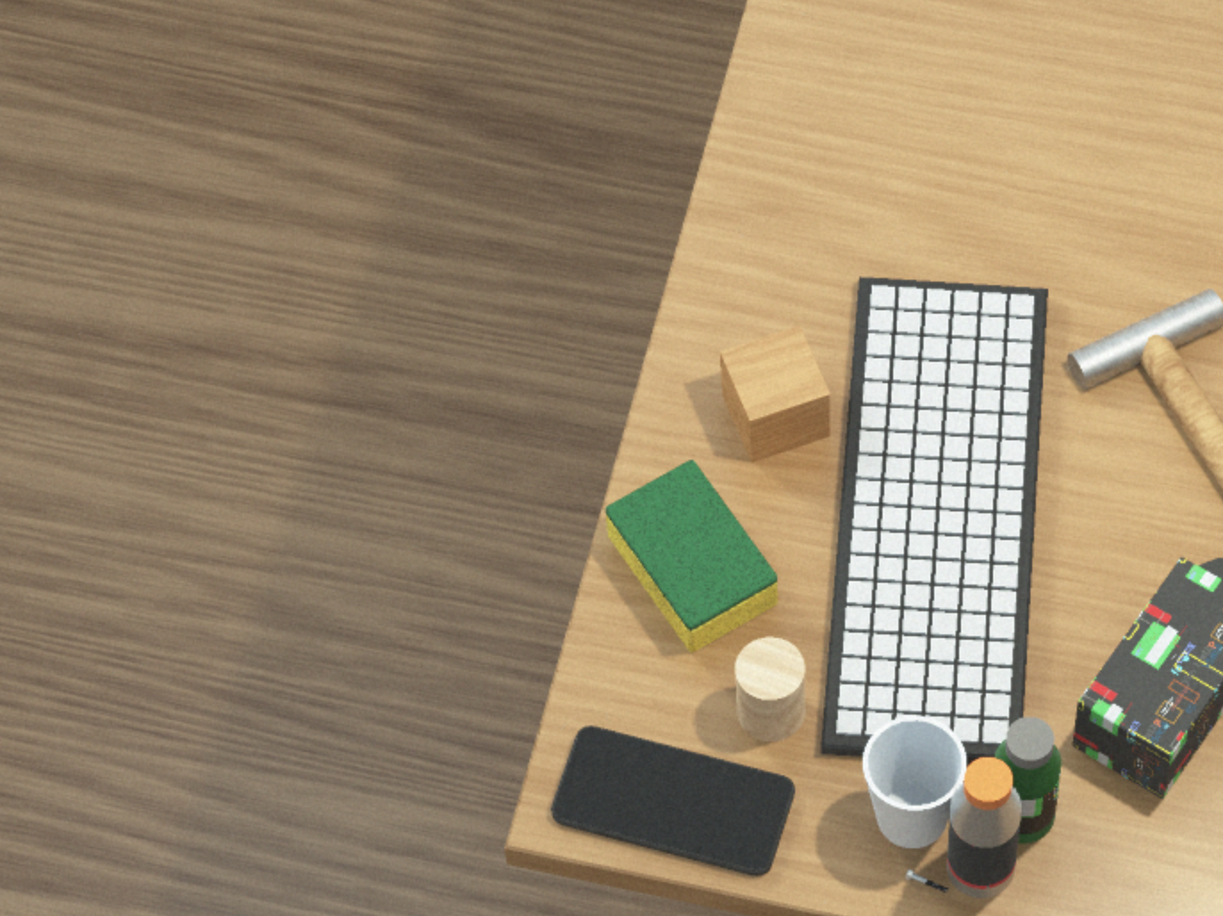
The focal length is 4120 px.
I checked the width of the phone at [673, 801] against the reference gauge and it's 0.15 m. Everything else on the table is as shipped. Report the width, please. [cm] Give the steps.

Actual size = 15.0 cm (from the question)
So the width is 15.0 cm.
